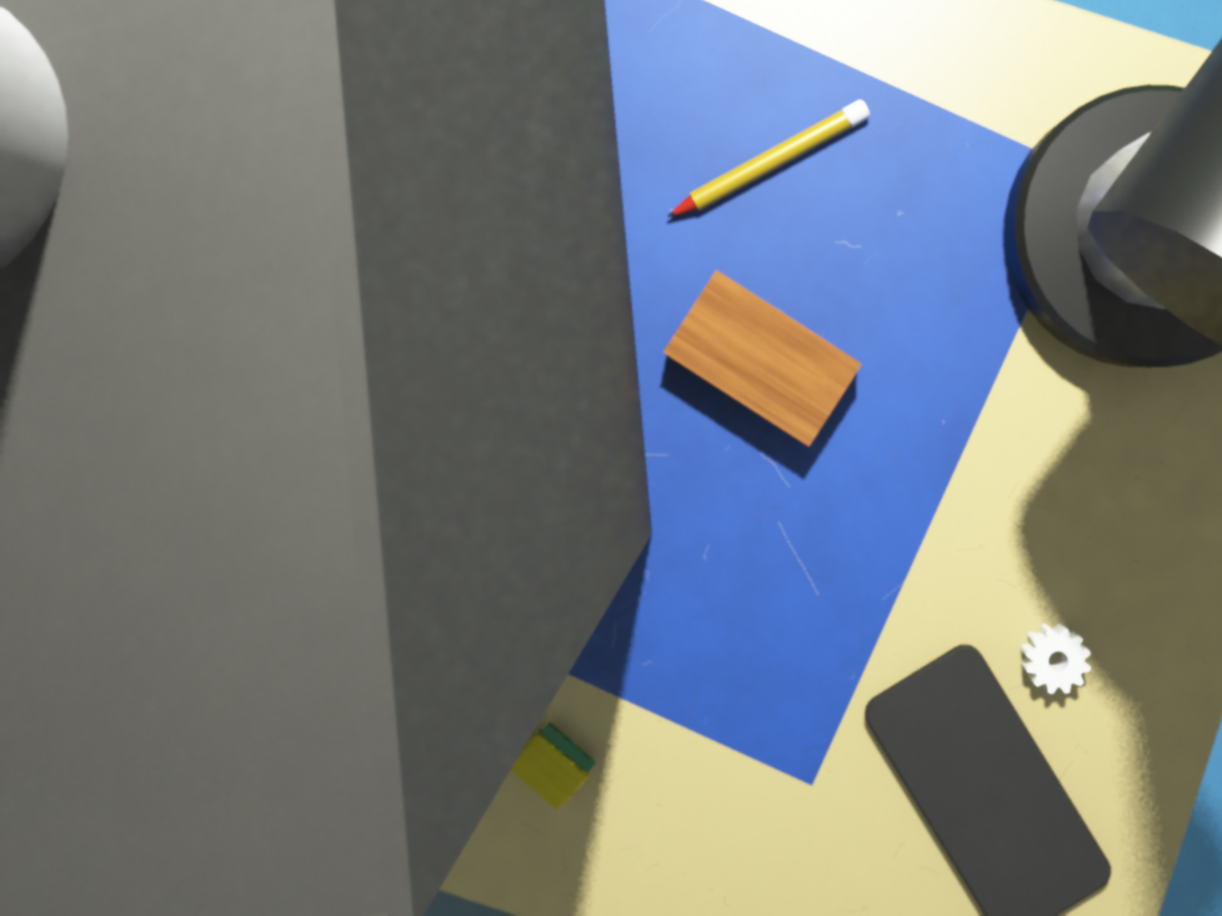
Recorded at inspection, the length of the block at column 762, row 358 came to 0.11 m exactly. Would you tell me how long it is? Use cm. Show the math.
Physical span = 11.0 cm (as stated)
No estimate is needed, so the answer is 11.0 cm.
